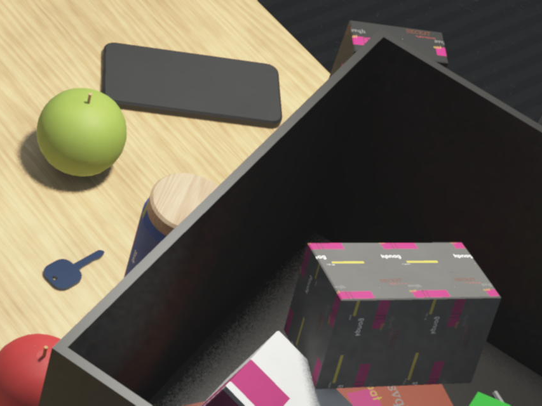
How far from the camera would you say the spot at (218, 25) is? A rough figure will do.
about 61 inches
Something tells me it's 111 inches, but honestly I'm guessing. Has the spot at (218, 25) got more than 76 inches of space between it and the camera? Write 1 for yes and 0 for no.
0
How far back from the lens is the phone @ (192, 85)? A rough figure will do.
about 58 inches
